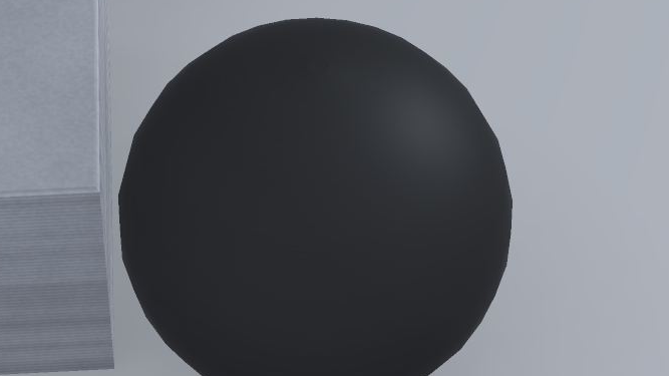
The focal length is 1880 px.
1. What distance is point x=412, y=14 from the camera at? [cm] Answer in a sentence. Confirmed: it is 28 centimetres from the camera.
Seen from the camera, point x=412, y=14 lies at a depth of 28 centimetres.
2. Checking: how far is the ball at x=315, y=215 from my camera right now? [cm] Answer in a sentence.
Along the camera's viewing axis, the ball at x=315, y=215 is 19.5 centimetres out.
